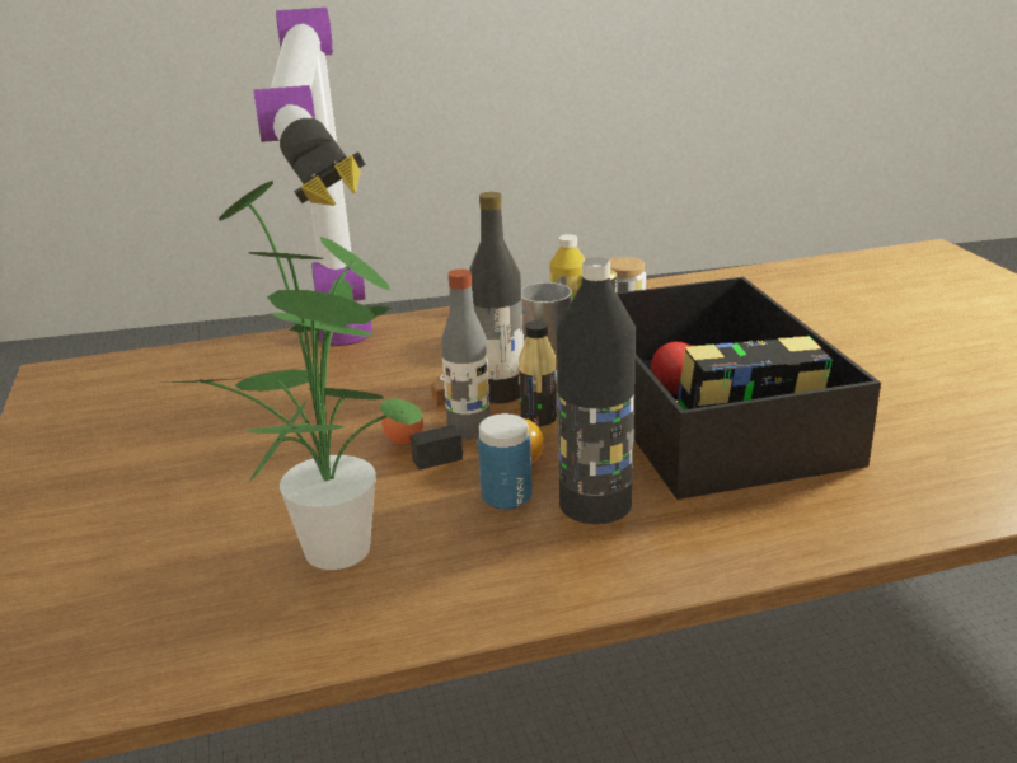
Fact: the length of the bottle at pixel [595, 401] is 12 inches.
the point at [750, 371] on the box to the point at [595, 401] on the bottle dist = 9 inches.
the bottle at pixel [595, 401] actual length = 12 inches.
